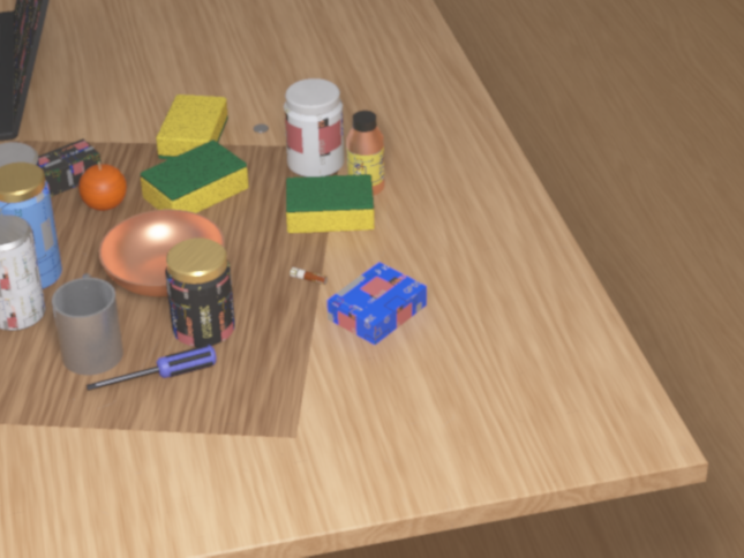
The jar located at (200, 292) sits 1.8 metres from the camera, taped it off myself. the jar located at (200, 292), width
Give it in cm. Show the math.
Distance ≈ 180.0 cm, as given
Edges: (168, 295), (231, 289)
Size in pixels = √((231 − 168)² + (295 − 289)²) = 63 px
Focal length ≈ 1650 px
Actual size = distance × size in pixels / focal length = 180.0 × 63 / 1650 = 6.9 cm
